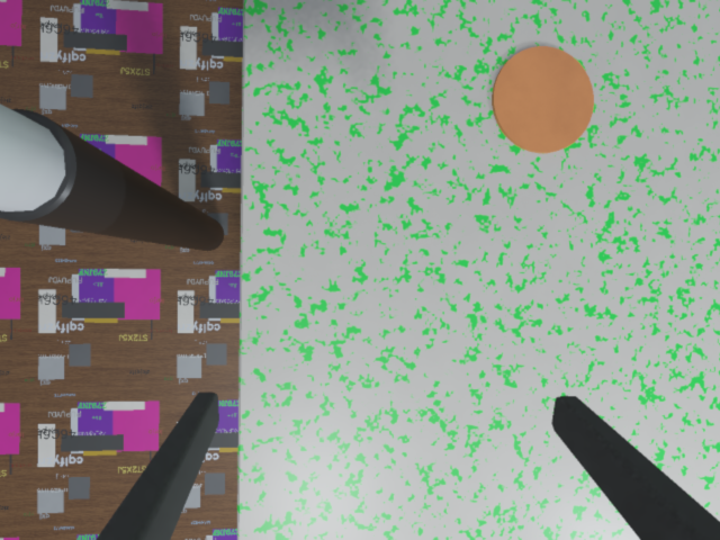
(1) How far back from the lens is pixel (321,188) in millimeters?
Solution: It's roughly 384 mm from the lens.
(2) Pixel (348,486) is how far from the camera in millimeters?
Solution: Maybe 392 mm.
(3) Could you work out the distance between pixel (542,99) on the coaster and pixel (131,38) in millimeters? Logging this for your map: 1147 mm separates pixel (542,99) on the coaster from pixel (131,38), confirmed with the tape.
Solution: It's 1147 mm, as stated.
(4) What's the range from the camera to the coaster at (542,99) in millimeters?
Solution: Depth: 424 mm.
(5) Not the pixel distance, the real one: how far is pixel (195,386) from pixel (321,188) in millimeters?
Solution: 957 mm
